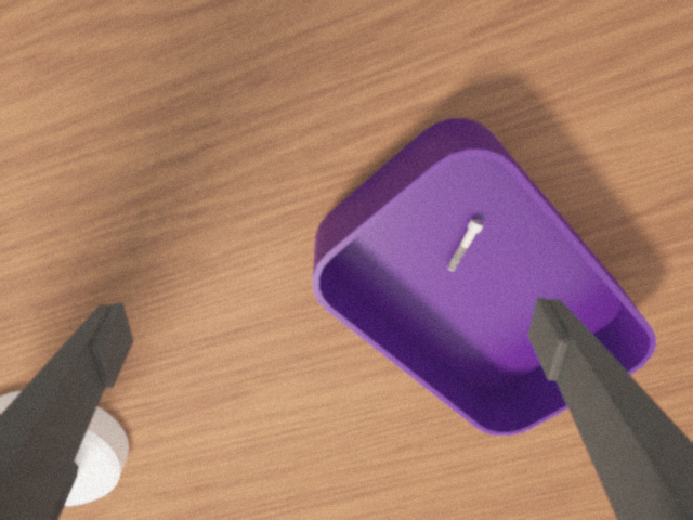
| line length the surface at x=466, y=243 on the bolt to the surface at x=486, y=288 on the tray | 0.04 metres. |
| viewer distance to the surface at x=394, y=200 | 0.21 metres. |
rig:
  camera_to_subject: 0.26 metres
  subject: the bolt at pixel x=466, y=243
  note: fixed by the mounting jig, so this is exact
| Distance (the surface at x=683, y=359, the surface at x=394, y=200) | 0.22 metres. |
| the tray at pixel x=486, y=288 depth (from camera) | 0.28 metres. |
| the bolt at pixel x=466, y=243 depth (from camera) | 0.26 metres. |
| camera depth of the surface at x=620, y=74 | 0.22 metres. |
